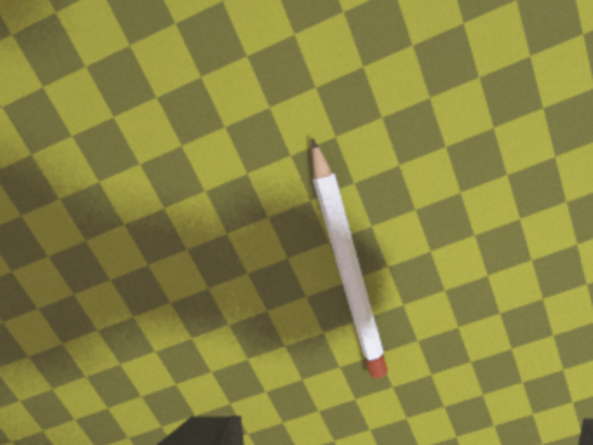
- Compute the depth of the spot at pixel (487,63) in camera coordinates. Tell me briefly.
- Depth: 15.7 centimetres.
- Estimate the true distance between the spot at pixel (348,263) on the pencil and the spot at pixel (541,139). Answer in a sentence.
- It's about 7.9 centimetres.
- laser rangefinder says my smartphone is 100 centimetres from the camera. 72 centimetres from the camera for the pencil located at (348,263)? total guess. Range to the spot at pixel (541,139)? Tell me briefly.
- Roughly 16 centimetres.
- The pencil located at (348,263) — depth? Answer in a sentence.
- The pencil located at (348,263) sits about 17.4 centimetres away.
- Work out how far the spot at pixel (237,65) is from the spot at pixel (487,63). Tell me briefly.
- Around 8.1 centimetres, point to point.
